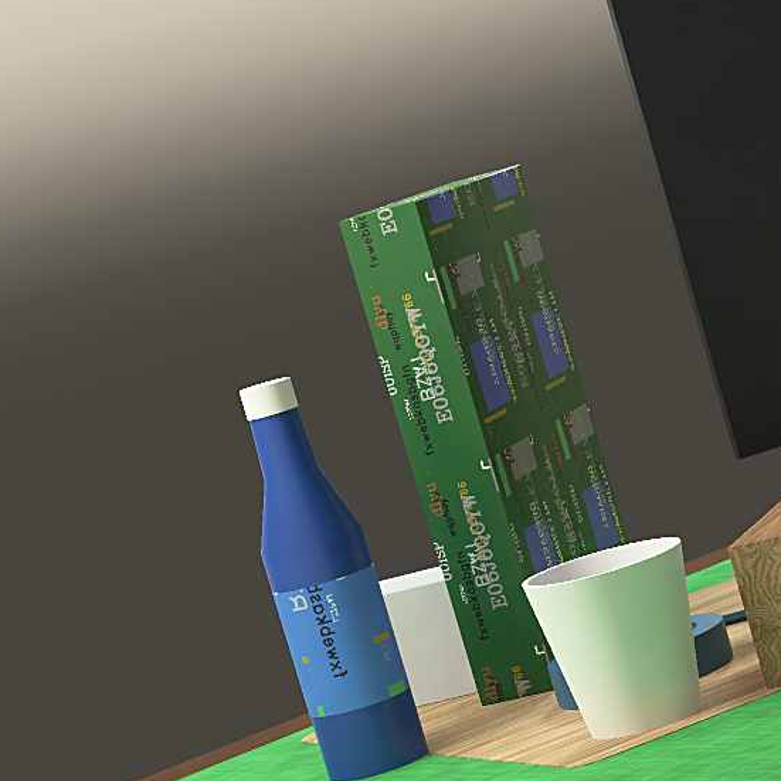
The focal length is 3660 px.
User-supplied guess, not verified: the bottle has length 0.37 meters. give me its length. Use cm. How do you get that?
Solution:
Distance from the camera ~ 208.7 cm
Edge pixels: (264, 382), (381, 773)
Span in pixels = sqrt((381 - 264)**2 + (773 - 382)**2) = 408 px
True span = distance from the camera * span in pixels / focal length = 208.7 * 408 / 3660 = 23.3 cm
